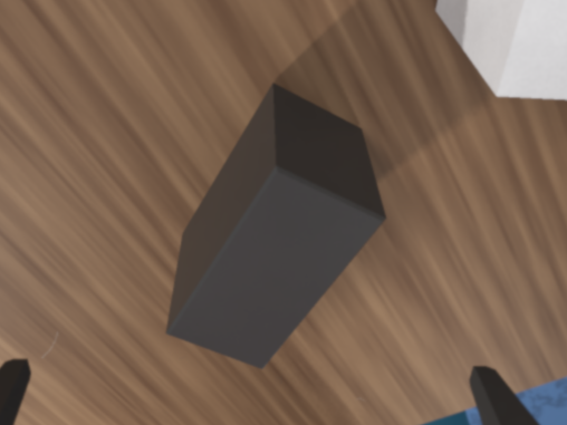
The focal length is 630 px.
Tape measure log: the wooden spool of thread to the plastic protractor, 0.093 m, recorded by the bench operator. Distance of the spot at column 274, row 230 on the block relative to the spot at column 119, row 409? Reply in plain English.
That's roughly 0.166 m.
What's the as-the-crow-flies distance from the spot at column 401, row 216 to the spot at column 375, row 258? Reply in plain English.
Approximately 0.02 m.
